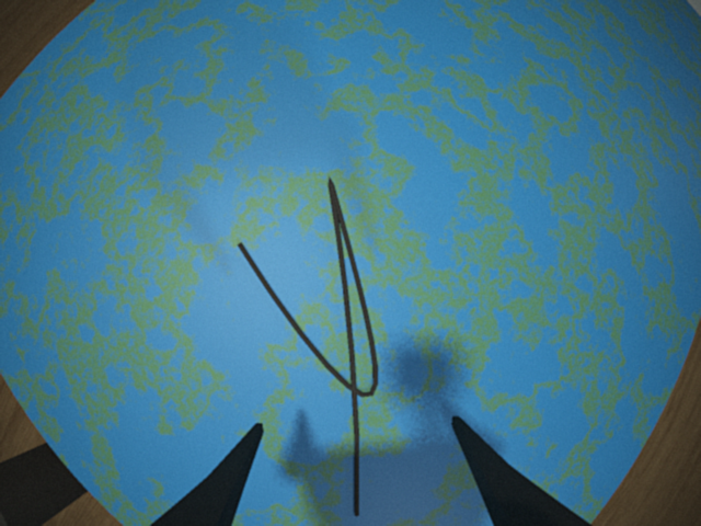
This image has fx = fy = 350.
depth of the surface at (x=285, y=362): 8 inches
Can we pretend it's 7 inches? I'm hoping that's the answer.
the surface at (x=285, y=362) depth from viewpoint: 8 inches
